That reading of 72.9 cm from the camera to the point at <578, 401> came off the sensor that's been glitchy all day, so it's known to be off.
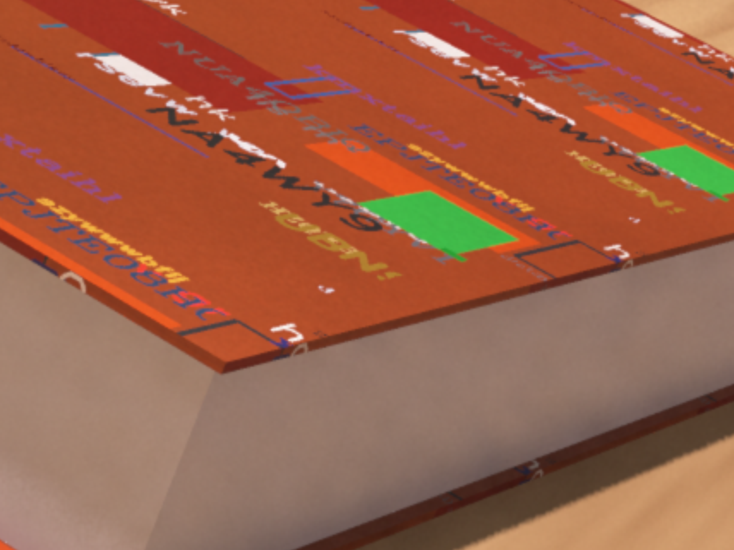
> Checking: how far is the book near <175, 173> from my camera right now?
24.9 cm
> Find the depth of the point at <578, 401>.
28.8 cm
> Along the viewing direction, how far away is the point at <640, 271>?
28.5 cm
